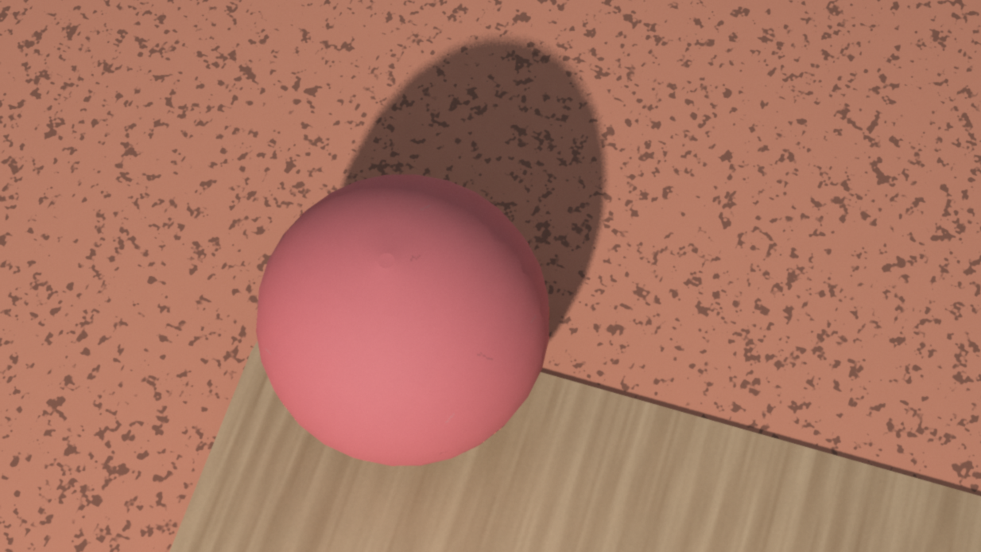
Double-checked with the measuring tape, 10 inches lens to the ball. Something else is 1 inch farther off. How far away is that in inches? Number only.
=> 11
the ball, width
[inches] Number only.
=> 2.1
